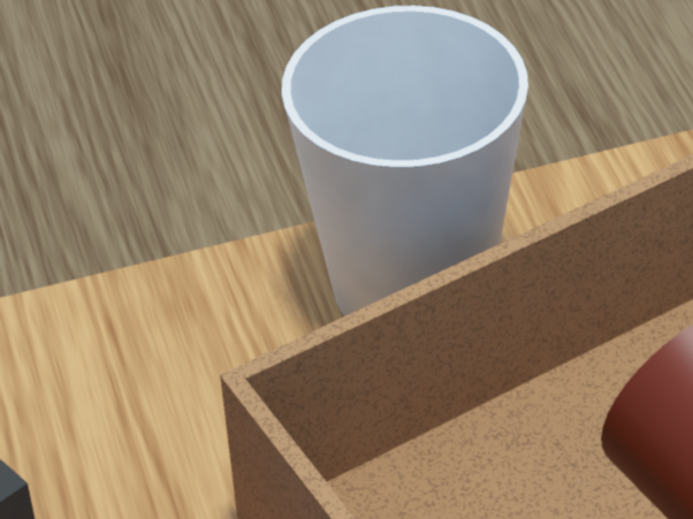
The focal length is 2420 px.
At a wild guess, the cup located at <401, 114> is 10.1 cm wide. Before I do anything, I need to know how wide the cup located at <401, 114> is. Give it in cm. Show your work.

Distance ≈ 87.3 cm
Edge pixels: (304, 176), (520, 120)
Size in the image = sqrt((520 - 304)^2 + (176 - 120)^2) = 223 px
True size = distance * size in the image / focal length = 87.3 * 223 / 2420 = 8.0 cm
